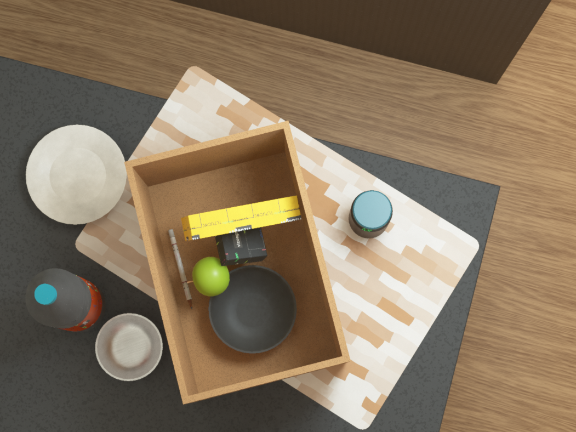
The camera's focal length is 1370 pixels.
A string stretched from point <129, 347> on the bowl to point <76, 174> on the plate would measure 31 cm.
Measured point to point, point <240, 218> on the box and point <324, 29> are 96 cm apart.
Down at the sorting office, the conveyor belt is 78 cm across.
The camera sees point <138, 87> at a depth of 305 cm.
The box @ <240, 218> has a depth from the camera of 211 cm.
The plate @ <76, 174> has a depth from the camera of 231 cm.
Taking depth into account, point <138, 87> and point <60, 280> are 109 cm apart.
